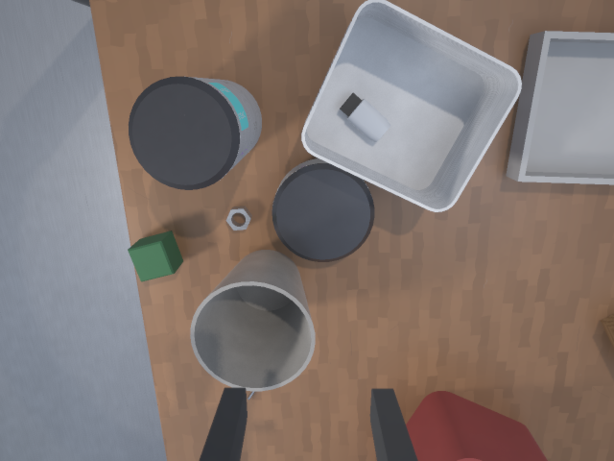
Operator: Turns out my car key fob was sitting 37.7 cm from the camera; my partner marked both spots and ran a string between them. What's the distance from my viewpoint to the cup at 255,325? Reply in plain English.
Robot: Estimated at 40.1 cm.
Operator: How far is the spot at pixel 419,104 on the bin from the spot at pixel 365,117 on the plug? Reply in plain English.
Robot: approx 4.8 cm
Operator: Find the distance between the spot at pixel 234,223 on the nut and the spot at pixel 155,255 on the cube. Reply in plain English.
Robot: Around 7.3 cm, point to point.
